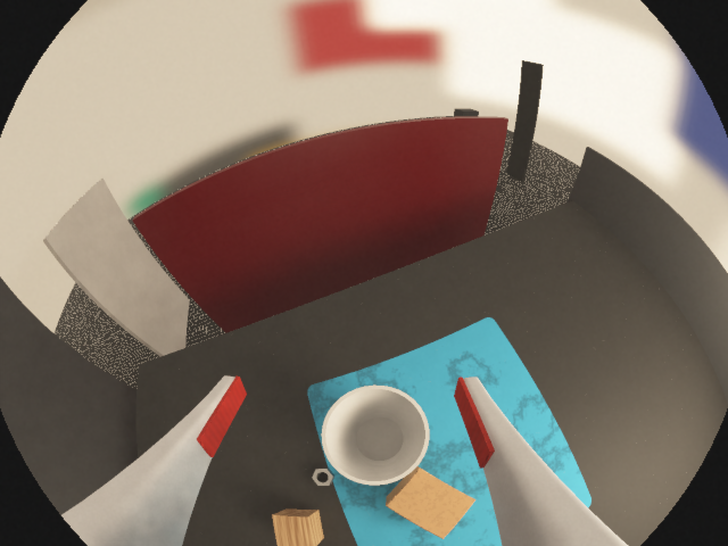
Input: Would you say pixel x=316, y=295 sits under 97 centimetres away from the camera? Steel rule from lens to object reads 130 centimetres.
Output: No
